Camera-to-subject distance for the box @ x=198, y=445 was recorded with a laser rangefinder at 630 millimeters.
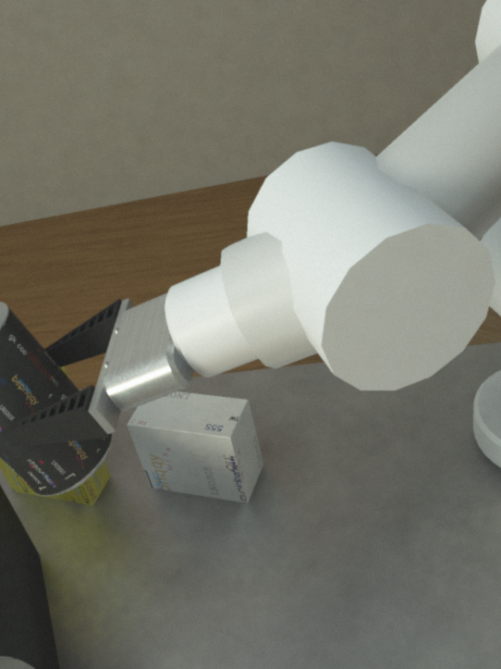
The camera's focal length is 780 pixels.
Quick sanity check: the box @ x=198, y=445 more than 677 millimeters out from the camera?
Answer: no
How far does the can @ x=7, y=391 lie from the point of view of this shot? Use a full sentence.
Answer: The camera sees the can @ x=7, y=391 at a depth of 426 millimeters.
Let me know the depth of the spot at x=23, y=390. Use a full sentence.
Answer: Relative to the camera, the spot at x=23, y=390 sits at a depth of 431 millimeters.
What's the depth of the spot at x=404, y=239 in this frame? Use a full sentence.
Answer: The spot at x=404, y=239 is at a depth of 332 millimeters.
